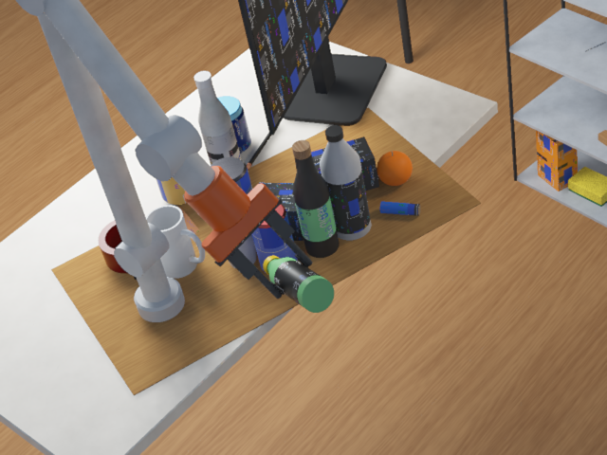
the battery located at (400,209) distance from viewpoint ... 2.13m
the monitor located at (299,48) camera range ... 2.23m
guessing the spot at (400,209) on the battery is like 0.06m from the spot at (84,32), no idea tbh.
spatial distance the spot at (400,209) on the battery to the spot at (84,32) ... 0.73m
